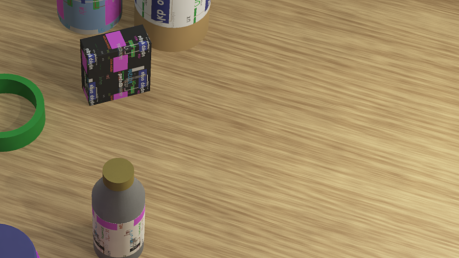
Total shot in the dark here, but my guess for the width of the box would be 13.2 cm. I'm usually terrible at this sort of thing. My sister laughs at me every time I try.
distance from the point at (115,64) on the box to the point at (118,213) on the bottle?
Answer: 22.2 cm
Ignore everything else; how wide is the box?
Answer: 7.9 cm
